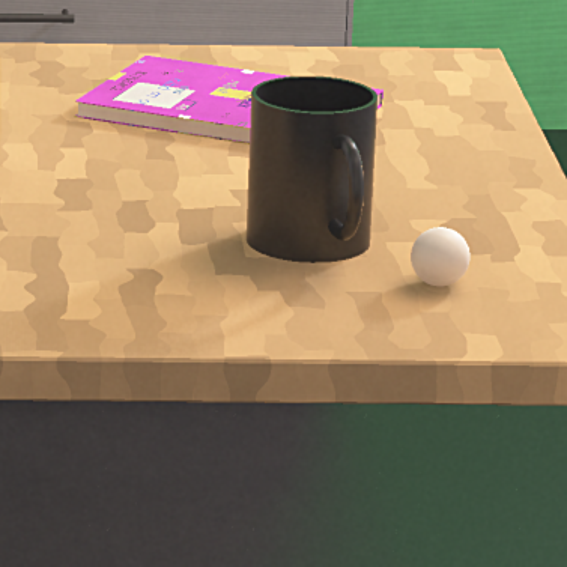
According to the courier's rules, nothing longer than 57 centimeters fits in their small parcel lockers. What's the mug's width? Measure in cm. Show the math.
Distance ≈ 202.5 cm
Edges: (249, 166), (374, 172)
Size in pixels = √((374 - 249)² + (172 - 166)²) = 125 px
Focal length ≈ 2940 px
Actual size = distance · size in pixels / focal length = 202.5 · 125 / 2940 = 8.6 cm
